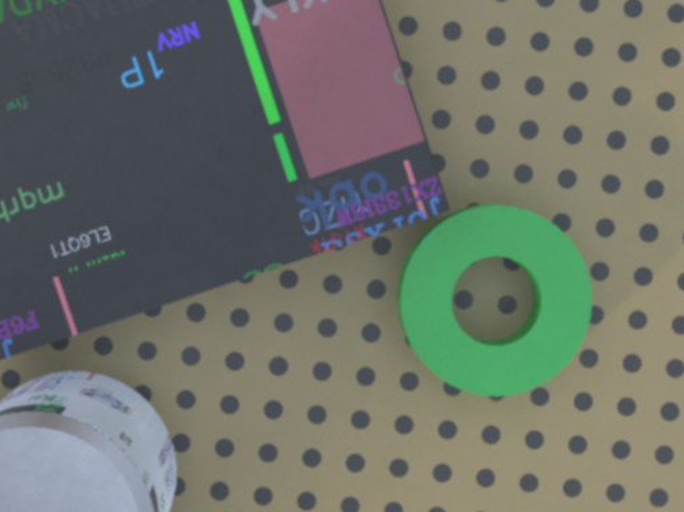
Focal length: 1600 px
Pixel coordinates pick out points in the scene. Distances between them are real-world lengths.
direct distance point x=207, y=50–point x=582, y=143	143 mm
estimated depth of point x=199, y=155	550 mm
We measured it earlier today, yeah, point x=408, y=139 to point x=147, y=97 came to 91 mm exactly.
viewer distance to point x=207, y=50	550 mm
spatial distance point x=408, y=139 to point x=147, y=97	91 mm
